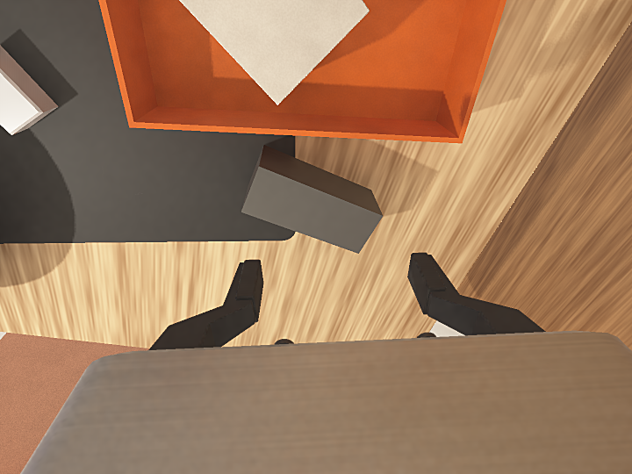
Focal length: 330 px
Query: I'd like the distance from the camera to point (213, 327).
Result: 102 millimeters
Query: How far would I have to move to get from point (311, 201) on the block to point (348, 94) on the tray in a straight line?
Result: 72 millimeters
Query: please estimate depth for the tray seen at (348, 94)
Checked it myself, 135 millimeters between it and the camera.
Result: 135 millimeters
